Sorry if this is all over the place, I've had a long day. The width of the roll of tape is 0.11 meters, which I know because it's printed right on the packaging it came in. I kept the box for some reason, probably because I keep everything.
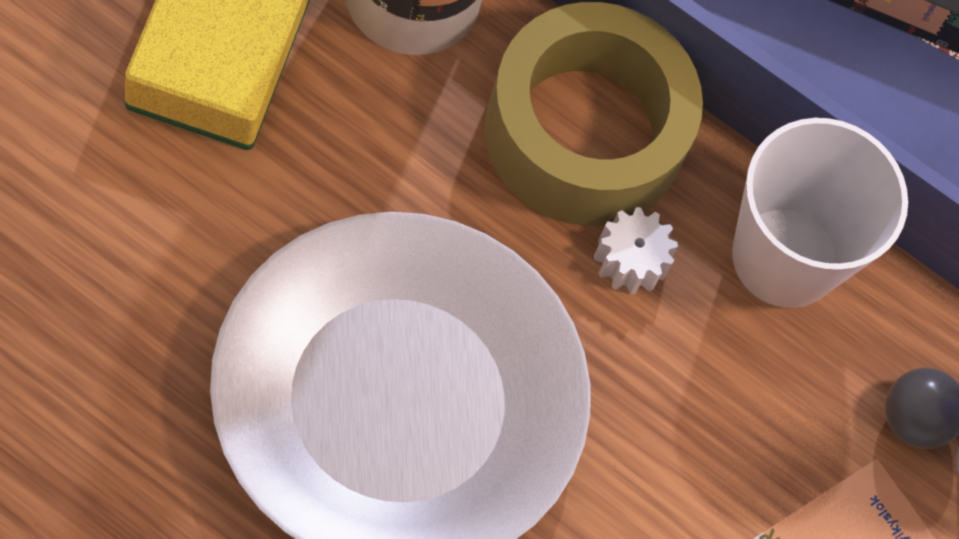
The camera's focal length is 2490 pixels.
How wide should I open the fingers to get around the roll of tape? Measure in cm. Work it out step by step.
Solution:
Actual size ≈ 11.0 cm (as stated)
So the width is 11.0 cm.
